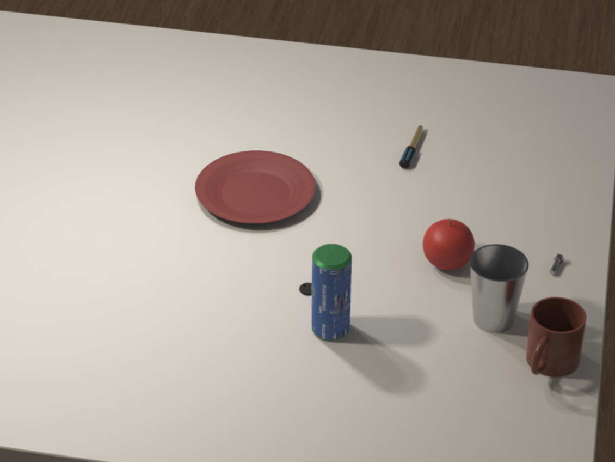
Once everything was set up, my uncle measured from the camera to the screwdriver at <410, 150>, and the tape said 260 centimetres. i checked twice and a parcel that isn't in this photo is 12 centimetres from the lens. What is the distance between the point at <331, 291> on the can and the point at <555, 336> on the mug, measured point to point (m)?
It comes to 0.3 meters.
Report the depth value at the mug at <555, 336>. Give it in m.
It's 2.18 meters away.
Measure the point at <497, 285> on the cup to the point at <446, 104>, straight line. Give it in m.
I get 0.58 meters.
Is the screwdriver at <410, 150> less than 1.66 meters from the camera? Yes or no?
no
